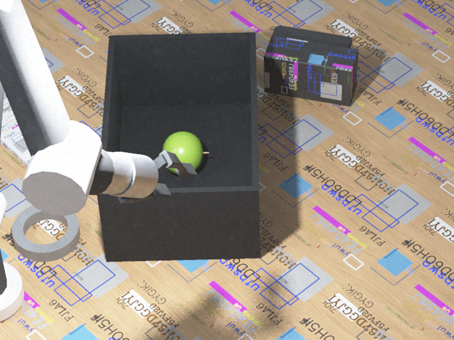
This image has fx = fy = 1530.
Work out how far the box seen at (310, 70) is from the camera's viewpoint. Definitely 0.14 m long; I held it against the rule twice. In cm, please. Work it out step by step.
Real size = 14.0 cm (given)
Edge pixels: (264, 63), (357, 78)
Apparent size = √((357 − 264)² + (78 − 63)²) = 94 px
Distance from the camera = focal length × real size ÷ apparent size = 1530 × 14.0 ÷ 94 = 227.9 cm
